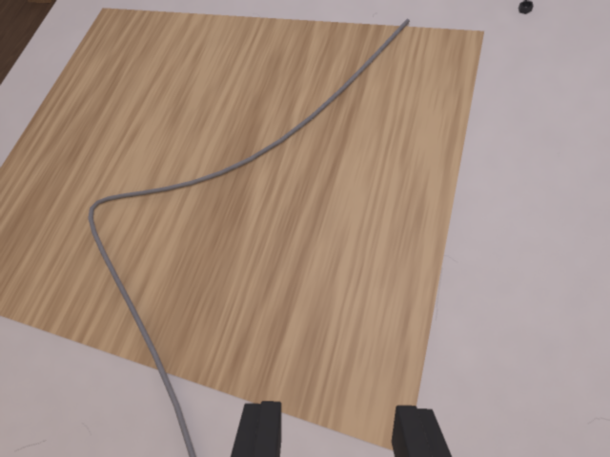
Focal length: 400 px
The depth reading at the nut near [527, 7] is 33.7 centimetres.
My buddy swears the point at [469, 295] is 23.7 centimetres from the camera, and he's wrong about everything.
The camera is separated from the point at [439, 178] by 28.8 centimetres.
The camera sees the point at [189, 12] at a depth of 41.2 centimetres.
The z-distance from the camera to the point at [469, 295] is 25.3 centimetres.
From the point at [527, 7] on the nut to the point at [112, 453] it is 45.5 centimetres.
